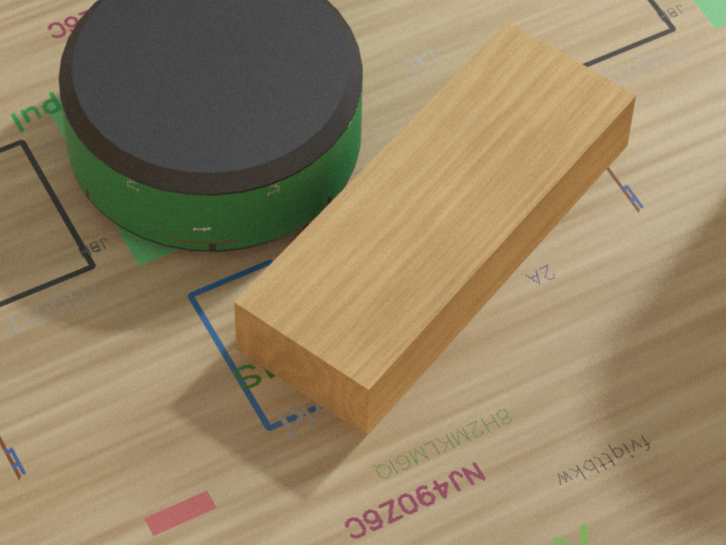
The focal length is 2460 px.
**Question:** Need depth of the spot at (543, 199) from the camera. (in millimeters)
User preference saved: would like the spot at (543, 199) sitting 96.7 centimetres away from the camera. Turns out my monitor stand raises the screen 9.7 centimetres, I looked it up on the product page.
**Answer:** around 675 millimetres

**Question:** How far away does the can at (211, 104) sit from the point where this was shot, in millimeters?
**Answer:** around 676 millimetres

